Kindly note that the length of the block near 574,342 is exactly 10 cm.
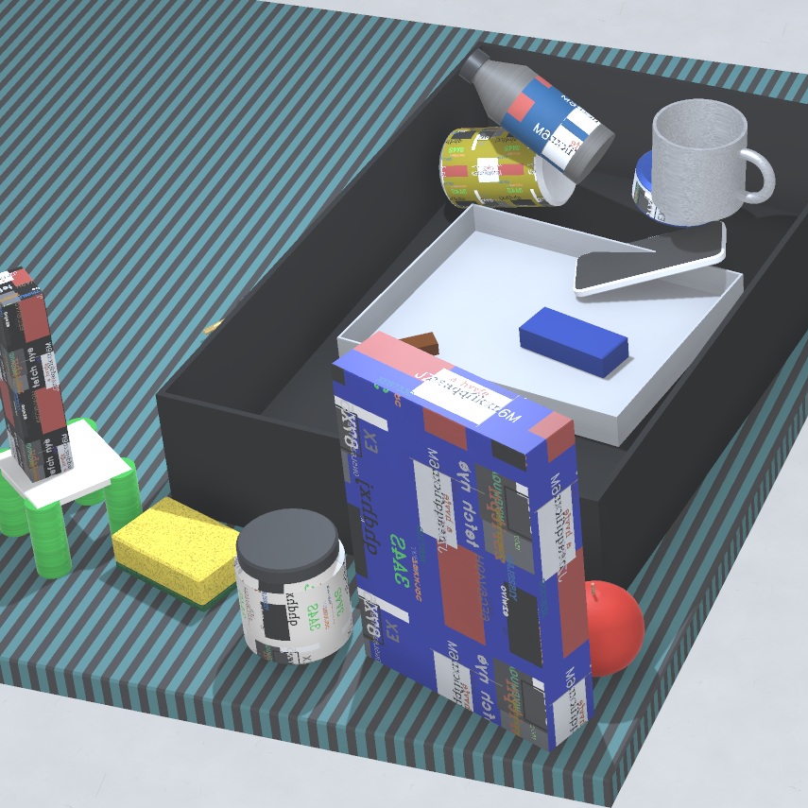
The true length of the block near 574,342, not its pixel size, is 10 cm.
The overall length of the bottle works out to 16 cm.
